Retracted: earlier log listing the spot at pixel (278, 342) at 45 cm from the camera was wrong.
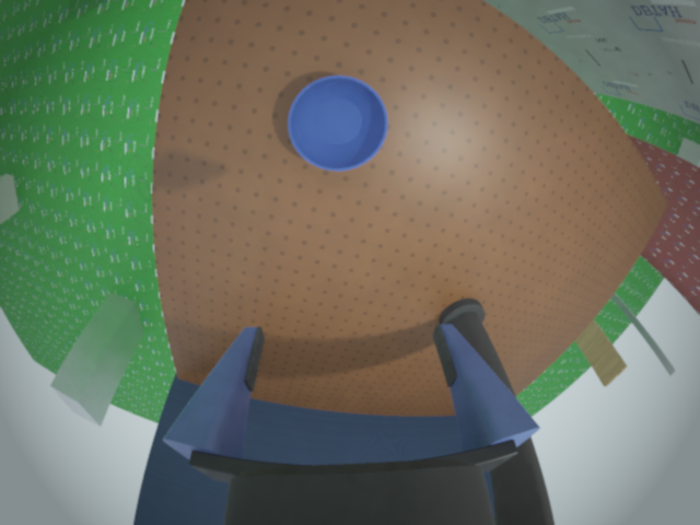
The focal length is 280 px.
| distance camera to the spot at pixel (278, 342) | 50.9 cm |
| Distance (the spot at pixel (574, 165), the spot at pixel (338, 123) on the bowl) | 38.2 cm |
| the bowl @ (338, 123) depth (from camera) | 29.5 cm |
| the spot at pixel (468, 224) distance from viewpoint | 38.5 cm |
